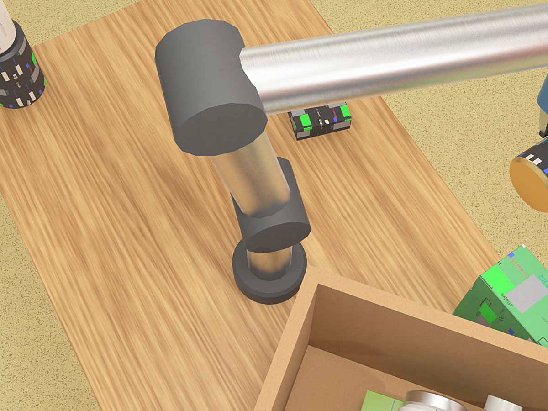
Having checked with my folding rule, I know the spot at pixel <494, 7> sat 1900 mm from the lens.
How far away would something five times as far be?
That comes to 9500 mm.

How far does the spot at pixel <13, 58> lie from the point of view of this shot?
The depth is 941 mm.

